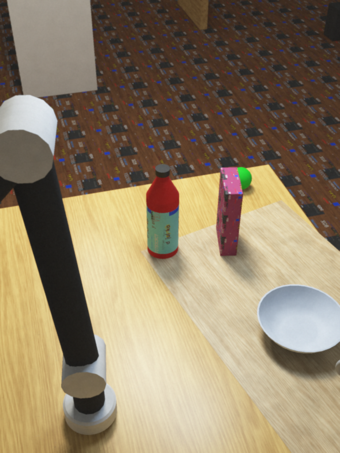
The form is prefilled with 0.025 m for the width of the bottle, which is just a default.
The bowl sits 1.148 m from the camera.
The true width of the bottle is 0.068 m.
